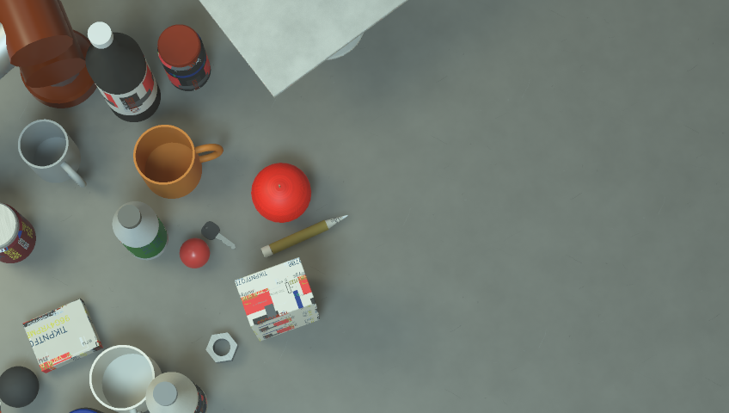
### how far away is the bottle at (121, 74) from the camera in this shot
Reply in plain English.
The camera is 2.06 metres from the bottle at (121, 74).

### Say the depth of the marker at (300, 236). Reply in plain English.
Its depth is about 2.21 metres.

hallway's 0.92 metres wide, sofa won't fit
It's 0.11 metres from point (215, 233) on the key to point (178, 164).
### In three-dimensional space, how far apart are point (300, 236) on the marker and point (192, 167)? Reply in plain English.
0.18 metres

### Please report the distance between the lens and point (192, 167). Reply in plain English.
2.08 metres from the camera.

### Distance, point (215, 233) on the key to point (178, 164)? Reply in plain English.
Straight line: 0.11 metres.

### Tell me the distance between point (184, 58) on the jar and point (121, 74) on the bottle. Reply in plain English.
Straight line: 0.11 metres.

